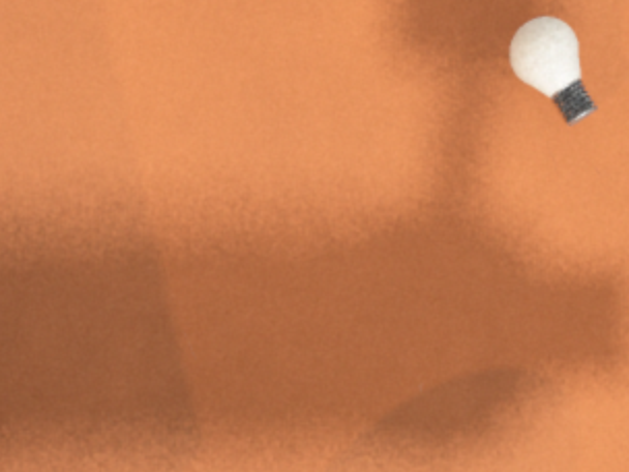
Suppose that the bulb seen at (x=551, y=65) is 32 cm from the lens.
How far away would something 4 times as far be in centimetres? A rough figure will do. 128 cm
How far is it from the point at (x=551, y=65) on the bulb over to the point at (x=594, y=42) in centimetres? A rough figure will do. ~3 cm
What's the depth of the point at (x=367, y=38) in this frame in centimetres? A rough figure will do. ~34 cm
